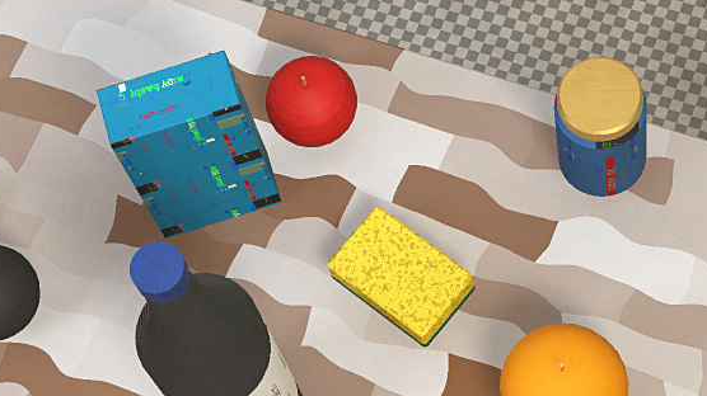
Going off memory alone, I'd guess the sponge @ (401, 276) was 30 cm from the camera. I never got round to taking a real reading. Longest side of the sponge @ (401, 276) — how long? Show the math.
Distance from the camera ≈ 138.3 cm
Edges: (350, 237), (453, 315)
Size in the image = √((453 − 350)² + (315 − 237)²) = 129 px
Focal length ≈ 2050 px
True size = distance from the camera × size in the image / focal length = 138.3 × 129 / 2050 = 8.7 cm
